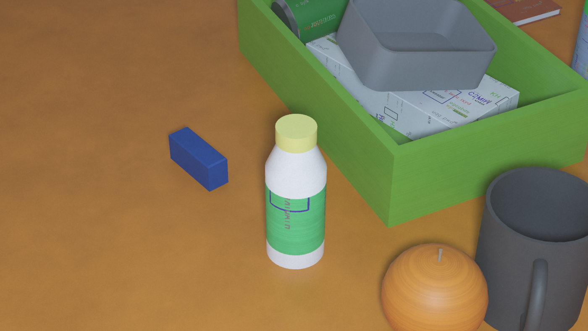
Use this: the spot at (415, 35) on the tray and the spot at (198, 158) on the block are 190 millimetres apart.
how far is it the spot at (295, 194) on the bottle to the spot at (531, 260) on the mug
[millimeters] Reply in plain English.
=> Between the spot at (295, 194) on the bottle and the spot at (531, 260) on the mug, the distance is 134 millimetres.
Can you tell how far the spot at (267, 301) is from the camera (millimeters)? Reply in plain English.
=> The z-distance from the camera to the spot at (267, 301) is 561 millimetres.
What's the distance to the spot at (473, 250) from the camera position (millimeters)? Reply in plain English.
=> In camera coordinates, the spot at (473, 250) has a depth of 595 millimetres.
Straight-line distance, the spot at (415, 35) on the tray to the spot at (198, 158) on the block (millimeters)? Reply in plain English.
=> As the crow flies, the spot at (415, 35) on the tray to the spot at (198, 158) on the block is 190 millimetres.
